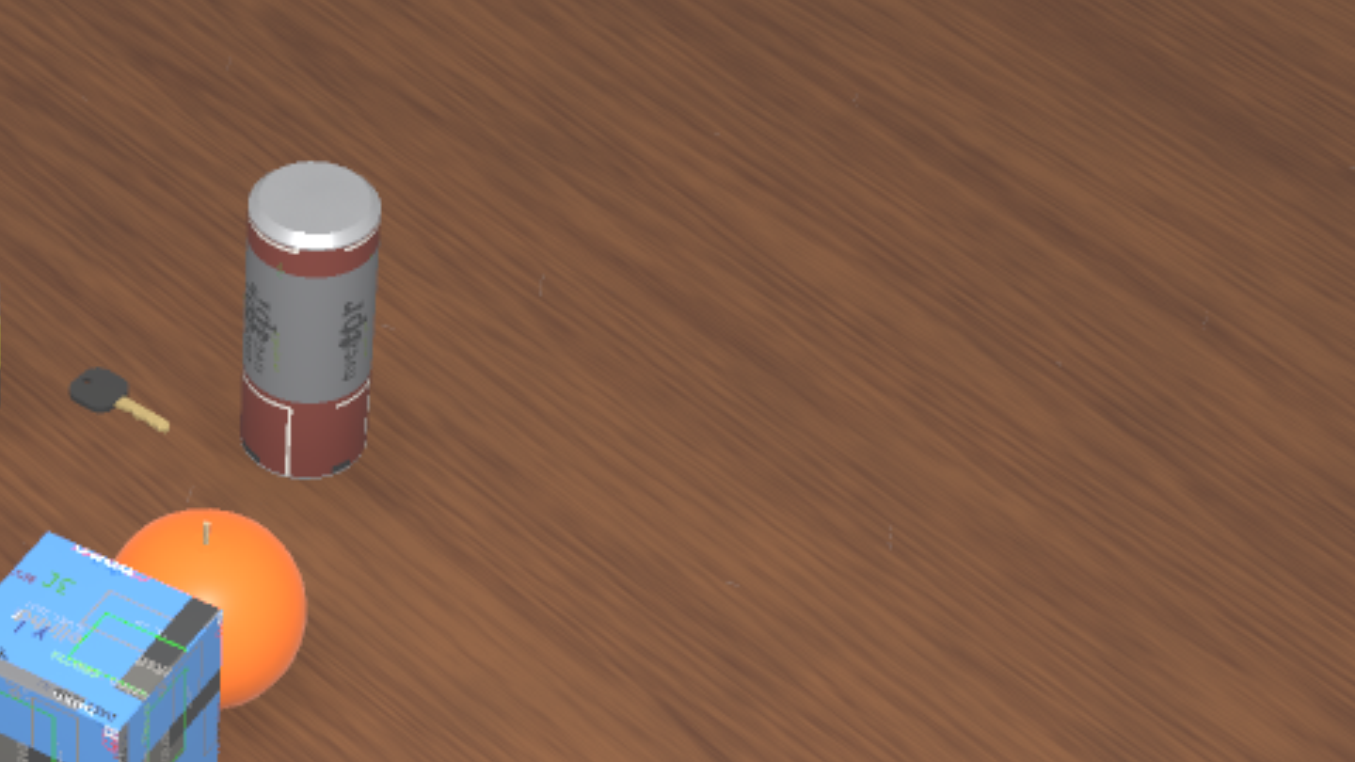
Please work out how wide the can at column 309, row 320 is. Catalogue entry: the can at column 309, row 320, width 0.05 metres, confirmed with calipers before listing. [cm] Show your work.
Physical span = 5.0 cm (from the question)
So the width is 5.0 cm.
